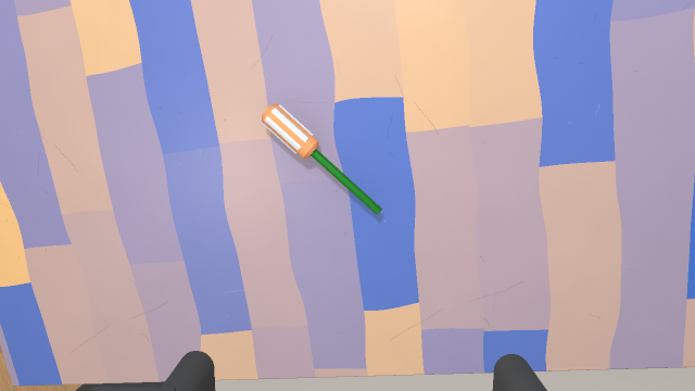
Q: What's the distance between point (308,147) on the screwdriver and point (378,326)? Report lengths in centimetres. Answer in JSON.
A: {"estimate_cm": 18.6}
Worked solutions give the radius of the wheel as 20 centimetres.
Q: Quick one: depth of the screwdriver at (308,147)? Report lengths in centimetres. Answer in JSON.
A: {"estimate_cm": 39.5}
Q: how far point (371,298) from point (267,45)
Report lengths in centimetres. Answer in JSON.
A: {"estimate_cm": 24.8}
